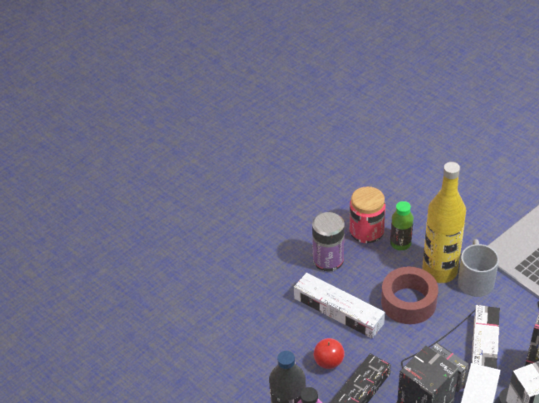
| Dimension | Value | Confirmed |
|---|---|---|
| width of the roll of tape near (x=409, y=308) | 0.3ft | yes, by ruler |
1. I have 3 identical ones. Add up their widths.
0.9ft
